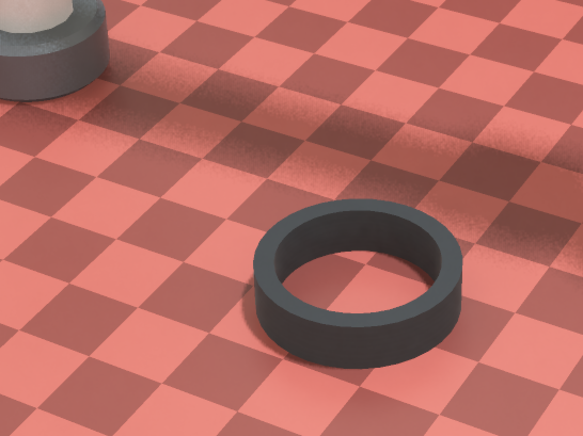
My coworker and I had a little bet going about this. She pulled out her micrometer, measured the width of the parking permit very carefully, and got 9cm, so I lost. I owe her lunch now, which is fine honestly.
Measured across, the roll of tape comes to 9.2cm.
